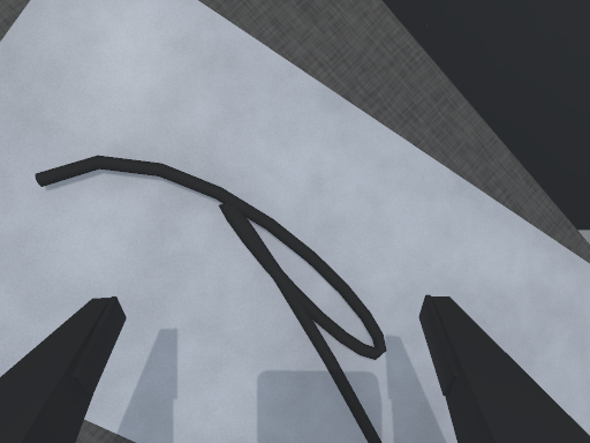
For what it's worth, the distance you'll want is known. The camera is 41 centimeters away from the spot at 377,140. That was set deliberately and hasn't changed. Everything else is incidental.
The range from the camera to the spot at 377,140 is 41 centimeters.
